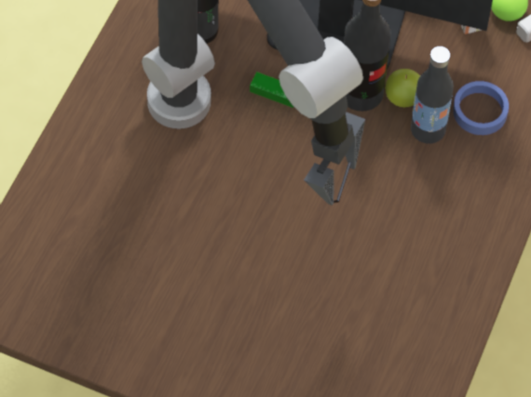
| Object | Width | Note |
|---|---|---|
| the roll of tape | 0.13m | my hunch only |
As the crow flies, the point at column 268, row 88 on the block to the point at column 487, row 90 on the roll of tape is 0.38m.
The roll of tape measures 0.09m across.
